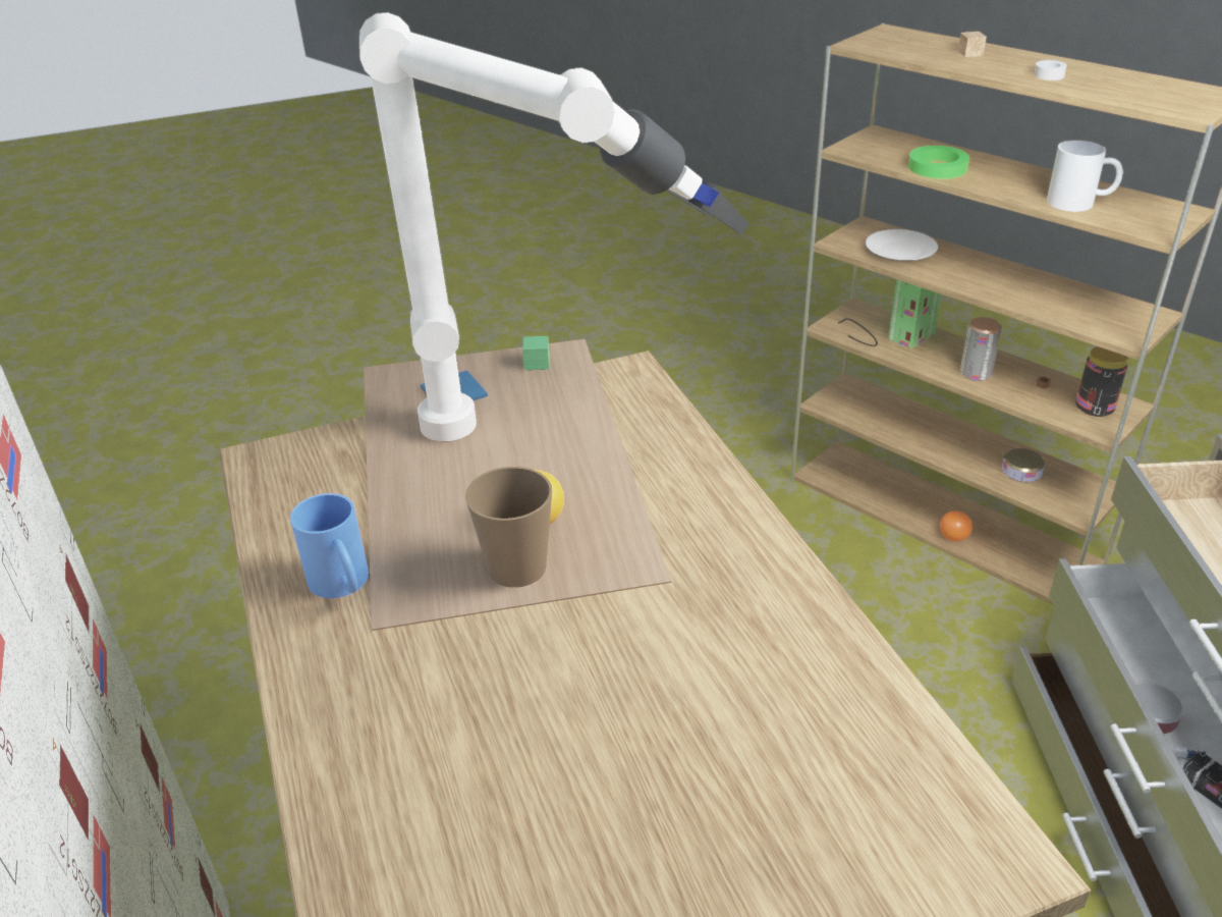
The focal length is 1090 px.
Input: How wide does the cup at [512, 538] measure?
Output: About 7.8 cm
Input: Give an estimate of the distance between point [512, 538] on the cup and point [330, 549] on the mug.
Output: About 18.8 cm
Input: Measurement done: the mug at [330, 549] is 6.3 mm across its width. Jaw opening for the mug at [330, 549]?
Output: I think there's been a mix-up: it looks like 6.3 cm, not 6.3 mm.
